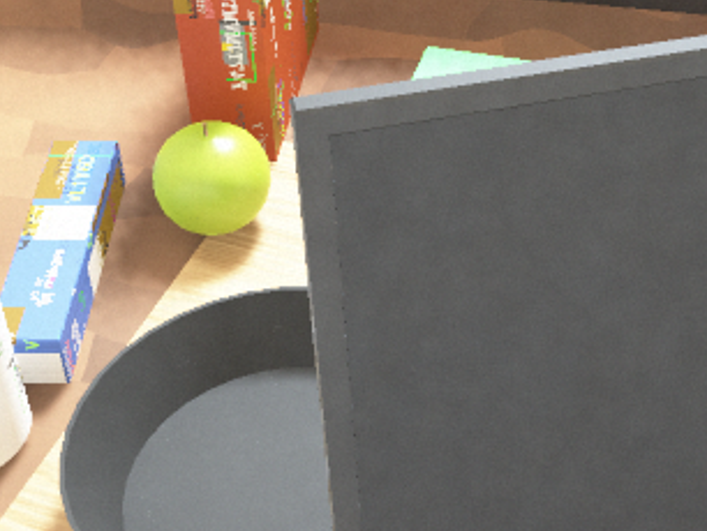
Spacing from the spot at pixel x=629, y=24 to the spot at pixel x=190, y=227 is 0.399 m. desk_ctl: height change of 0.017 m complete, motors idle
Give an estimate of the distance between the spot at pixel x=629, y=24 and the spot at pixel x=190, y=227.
It comes to 0.399 m.

